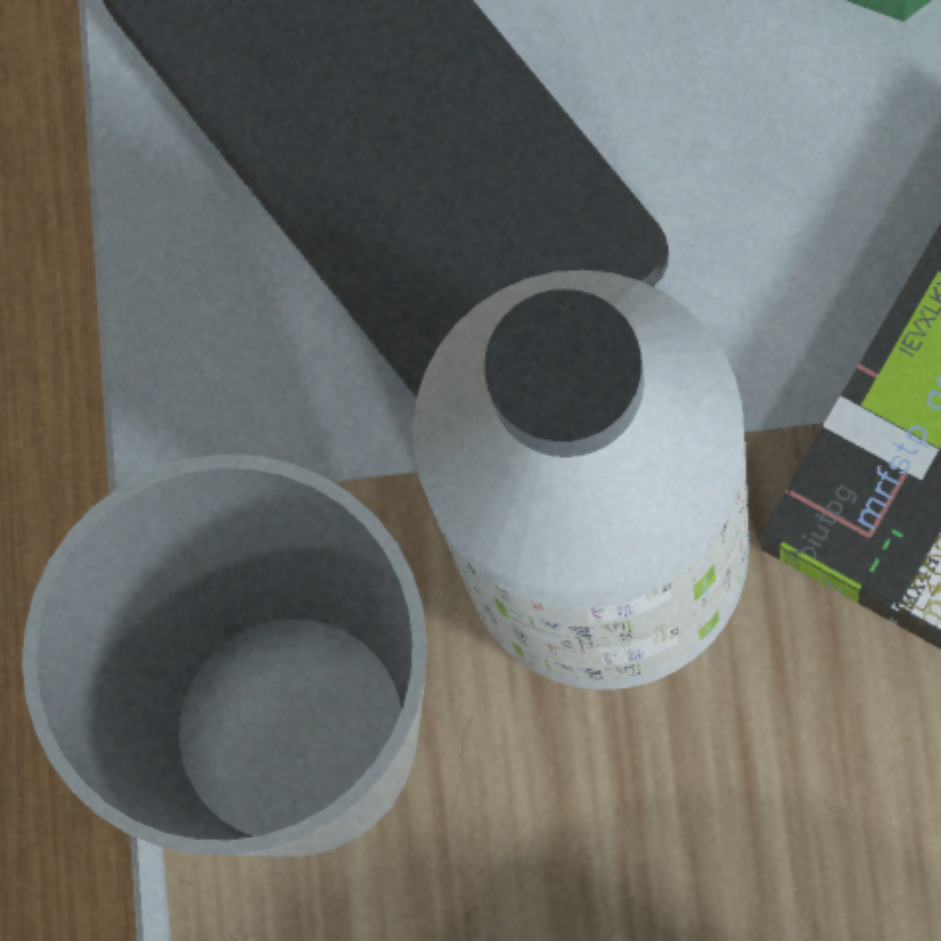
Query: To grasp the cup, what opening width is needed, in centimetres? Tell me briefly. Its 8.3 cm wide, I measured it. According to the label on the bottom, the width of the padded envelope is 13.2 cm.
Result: 8.3 cm, as you mentioned.
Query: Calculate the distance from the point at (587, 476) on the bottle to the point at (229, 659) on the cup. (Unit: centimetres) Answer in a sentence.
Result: I get 17.2 cm.
